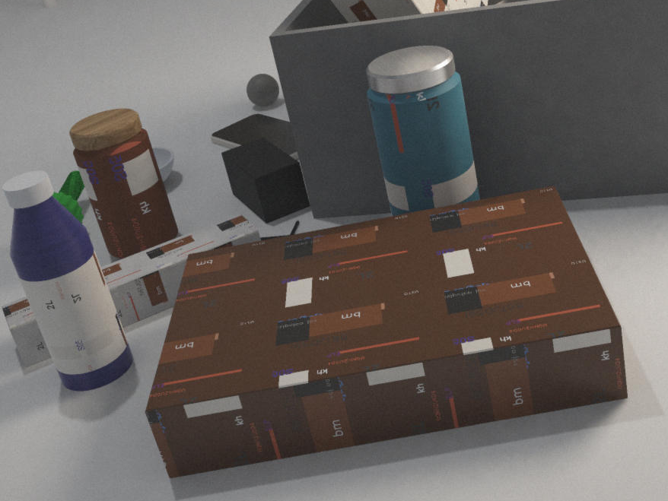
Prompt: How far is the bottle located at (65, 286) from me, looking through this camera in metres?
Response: That's 0.679 m.

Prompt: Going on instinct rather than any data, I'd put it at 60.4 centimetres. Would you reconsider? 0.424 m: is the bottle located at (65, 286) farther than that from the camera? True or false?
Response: true

